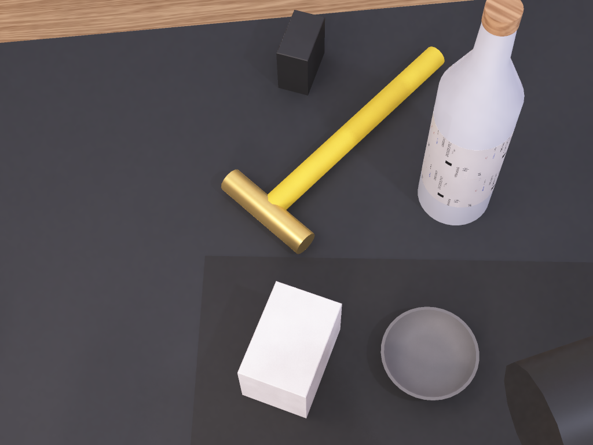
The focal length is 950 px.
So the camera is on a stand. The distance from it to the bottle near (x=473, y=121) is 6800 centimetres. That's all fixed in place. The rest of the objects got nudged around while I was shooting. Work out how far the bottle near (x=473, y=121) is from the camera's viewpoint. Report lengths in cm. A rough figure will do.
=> 6800 centimetres can't be right. It looks like about 82 centimetres.
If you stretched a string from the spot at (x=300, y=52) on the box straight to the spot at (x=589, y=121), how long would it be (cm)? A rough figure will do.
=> about 33 centimetres
